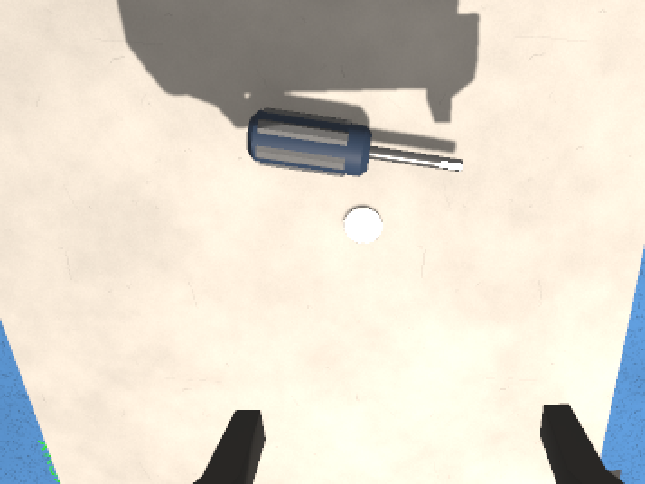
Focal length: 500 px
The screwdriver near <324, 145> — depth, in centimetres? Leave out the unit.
21.6
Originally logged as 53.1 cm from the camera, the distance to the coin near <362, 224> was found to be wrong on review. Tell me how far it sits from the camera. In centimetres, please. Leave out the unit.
25.3
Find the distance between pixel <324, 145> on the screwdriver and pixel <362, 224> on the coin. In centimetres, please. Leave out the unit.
5.3
